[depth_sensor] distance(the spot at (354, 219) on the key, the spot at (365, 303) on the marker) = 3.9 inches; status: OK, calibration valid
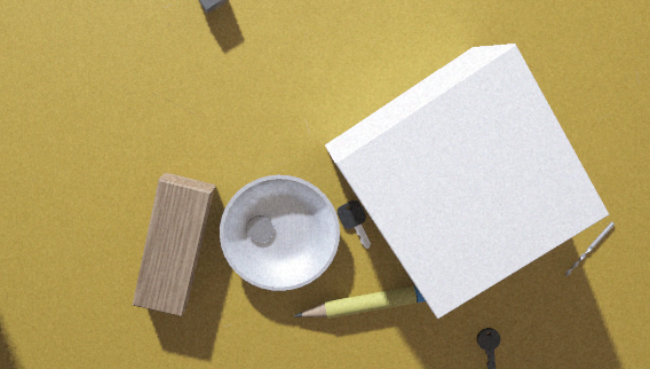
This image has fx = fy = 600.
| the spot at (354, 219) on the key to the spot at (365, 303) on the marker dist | 3.9 inches. |
